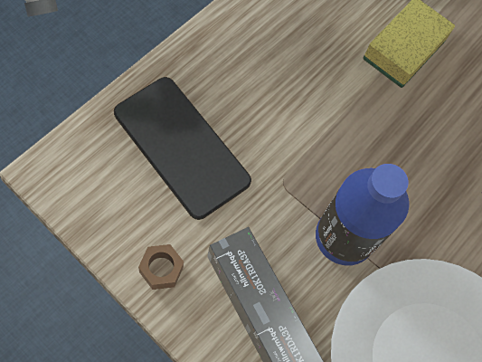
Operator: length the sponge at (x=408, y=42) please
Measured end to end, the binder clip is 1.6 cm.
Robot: I make the sponge at (x=408, y=42) about 9 cm.
